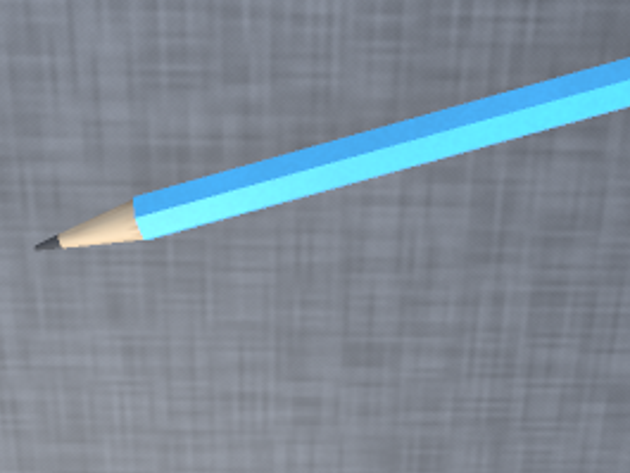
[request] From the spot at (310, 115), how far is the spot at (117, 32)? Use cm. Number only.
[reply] 2.8
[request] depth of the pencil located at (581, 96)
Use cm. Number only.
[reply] 16.1
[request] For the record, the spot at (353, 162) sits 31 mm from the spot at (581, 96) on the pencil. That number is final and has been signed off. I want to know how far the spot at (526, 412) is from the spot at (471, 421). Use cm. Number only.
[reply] 0.9
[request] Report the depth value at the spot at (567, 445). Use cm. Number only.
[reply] 19.5
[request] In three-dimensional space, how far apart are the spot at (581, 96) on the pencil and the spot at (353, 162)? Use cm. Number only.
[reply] 3.1
